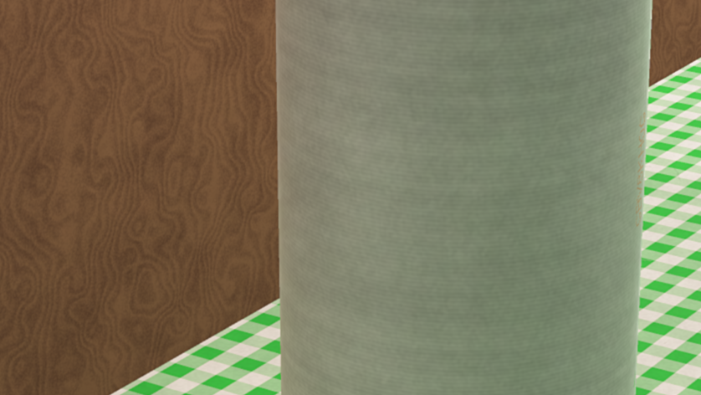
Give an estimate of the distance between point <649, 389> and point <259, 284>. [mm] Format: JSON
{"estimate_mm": 448}
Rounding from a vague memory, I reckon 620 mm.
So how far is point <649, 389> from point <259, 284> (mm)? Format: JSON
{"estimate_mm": 448}
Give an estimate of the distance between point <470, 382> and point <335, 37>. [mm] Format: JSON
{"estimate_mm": 52}
